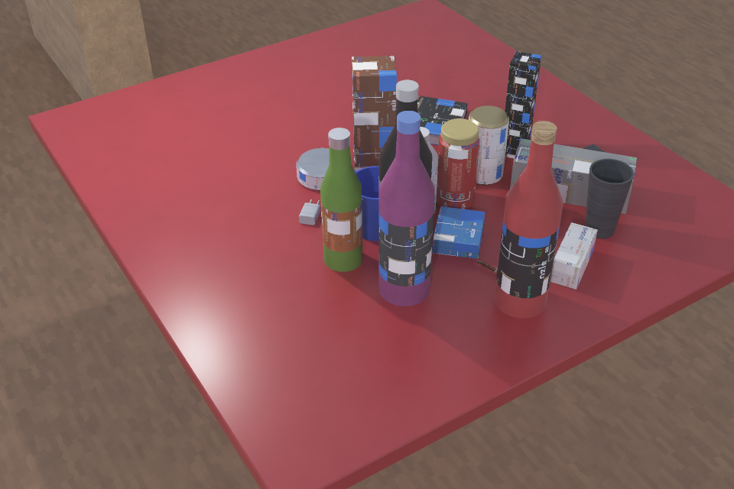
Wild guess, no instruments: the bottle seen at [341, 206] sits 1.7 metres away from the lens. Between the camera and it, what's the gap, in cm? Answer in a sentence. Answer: The camera is 131 cm from the bottle seen at [341, 206].
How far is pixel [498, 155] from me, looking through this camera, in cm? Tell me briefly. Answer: Maybe 152 cm.
